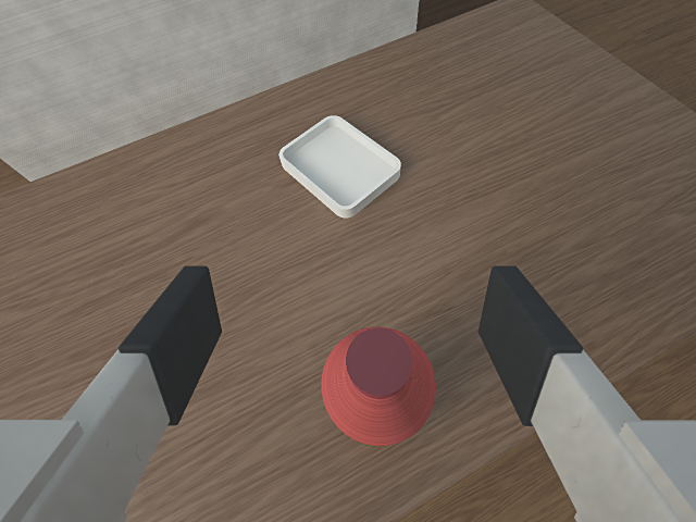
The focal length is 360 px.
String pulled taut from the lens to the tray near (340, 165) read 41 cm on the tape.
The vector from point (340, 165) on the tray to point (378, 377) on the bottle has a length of 31.1 cm.
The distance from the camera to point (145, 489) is 27.8 cm.
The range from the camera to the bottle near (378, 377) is 13.9 cm.
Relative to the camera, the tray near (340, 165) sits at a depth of 41 cm.
